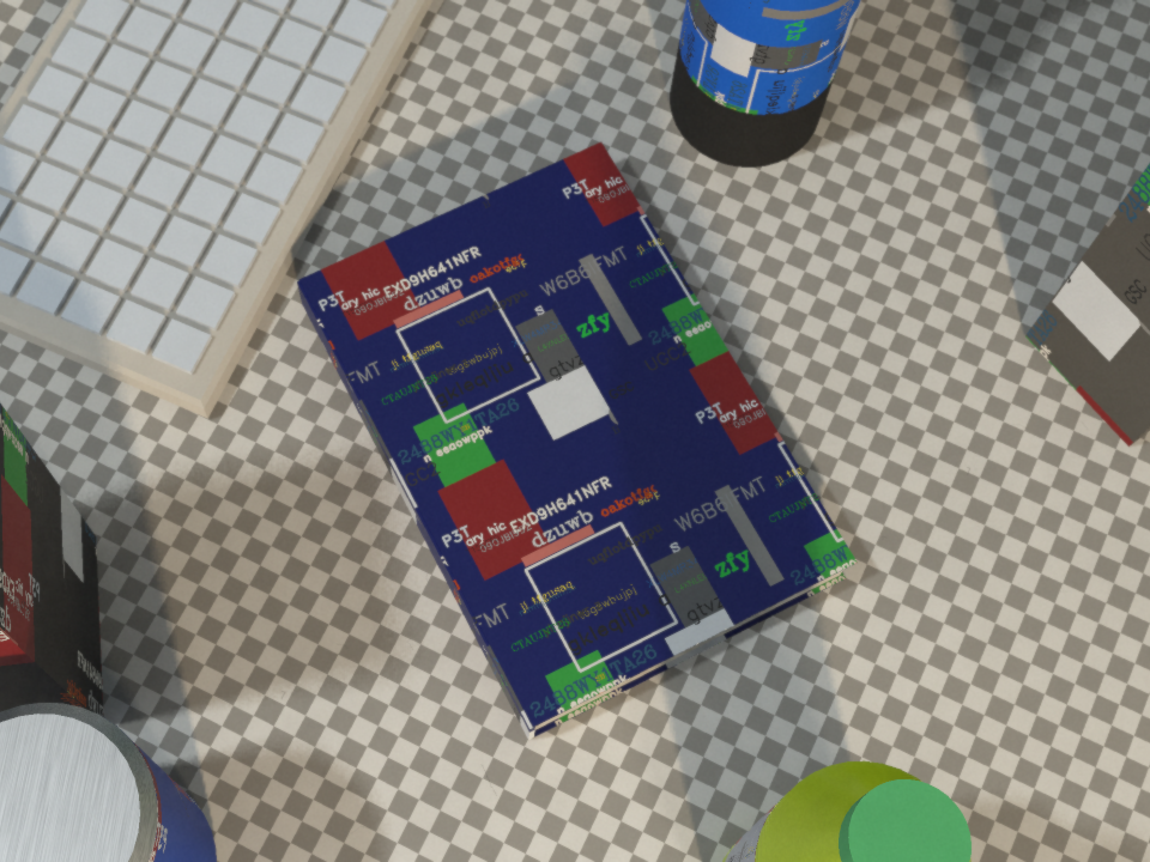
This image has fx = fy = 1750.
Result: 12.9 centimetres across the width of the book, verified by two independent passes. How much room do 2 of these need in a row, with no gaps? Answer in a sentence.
It works out to 25.8 centimetres.
